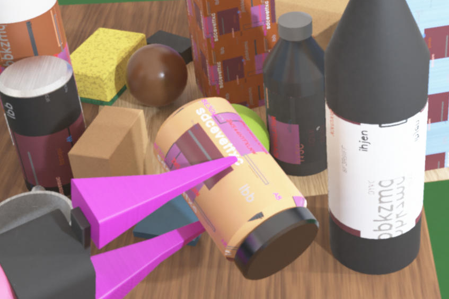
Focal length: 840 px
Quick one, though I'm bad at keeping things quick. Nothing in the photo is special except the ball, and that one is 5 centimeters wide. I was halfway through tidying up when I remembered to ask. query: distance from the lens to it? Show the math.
Physical size = 5.0 cm, as given
Opposite edges: (133, 53), (178, 97)
Size in pixels = sqrt((178 - 133)^2 + (97 - 53)^2) = 63 px
Depth = focal length * physical size / size in pixels = 840 * 5.0 / 63 = 66.7 cm
